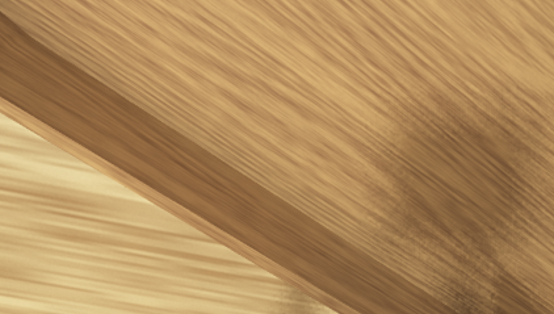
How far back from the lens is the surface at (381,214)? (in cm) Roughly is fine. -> 19 centimetres
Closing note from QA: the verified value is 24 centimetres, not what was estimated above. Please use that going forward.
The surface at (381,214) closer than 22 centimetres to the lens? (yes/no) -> no
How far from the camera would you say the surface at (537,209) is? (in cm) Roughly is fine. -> 23 centimetres
